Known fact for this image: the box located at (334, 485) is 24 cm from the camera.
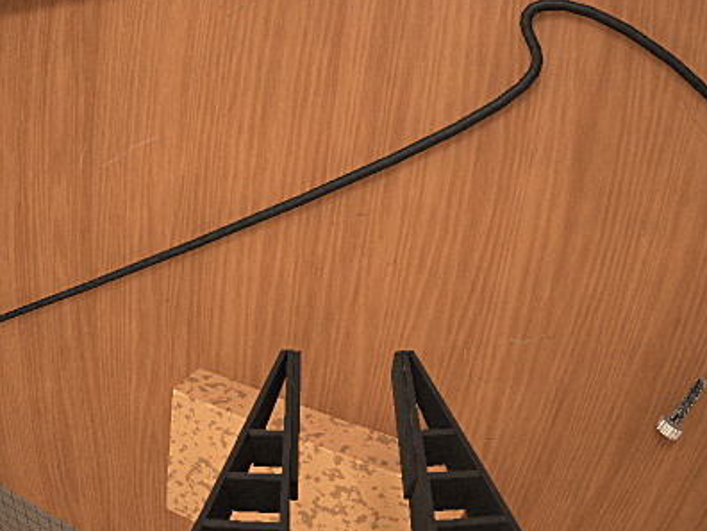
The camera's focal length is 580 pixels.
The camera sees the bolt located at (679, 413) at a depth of 21 cm.
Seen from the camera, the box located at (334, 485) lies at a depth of 24 cm.
